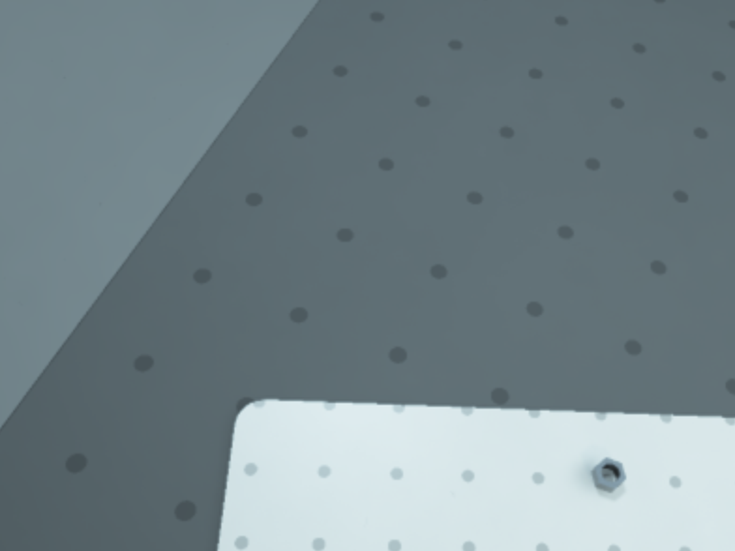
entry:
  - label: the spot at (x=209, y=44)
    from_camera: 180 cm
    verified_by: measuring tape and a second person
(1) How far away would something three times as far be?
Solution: 540 cm
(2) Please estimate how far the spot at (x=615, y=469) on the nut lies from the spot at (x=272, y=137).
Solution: 27.5 cm
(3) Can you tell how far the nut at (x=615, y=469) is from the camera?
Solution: 35.3 cm
